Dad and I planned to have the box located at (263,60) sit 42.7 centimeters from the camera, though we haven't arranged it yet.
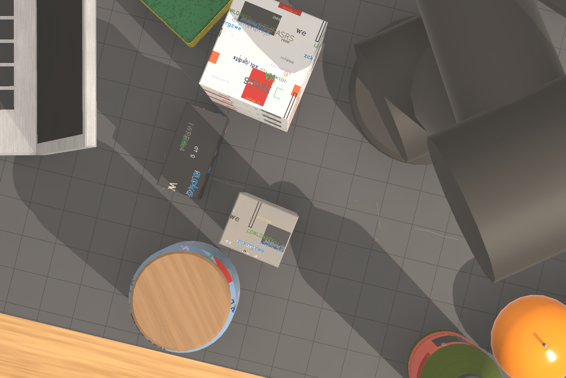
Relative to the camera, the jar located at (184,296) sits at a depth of 104.2 centimeters.
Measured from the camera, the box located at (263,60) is 97.6 centimeters away.
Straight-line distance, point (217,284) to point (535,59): 32.6 centimeters.
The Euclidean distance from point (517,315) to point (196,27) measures 33.8 centimeters.
